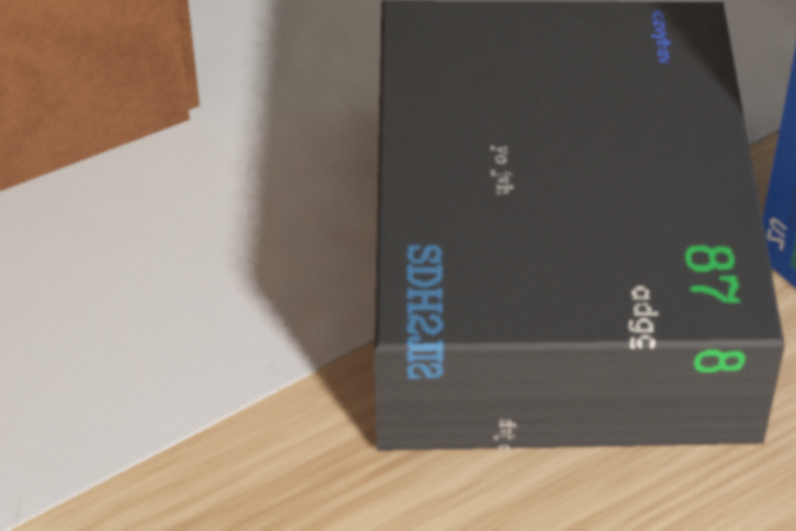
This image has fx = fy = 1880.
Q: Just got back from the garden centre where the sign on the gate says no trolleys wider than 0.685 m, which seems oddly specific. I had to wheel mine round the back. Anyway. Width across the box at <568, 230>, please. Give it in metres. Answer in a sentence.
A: The width of the box at <568, 230> is 0.069 m.
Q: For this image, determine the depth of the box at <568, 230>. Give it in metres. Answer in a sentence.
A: In camera coordinates, the box at <568, 230> has a depth of 0.336 m.
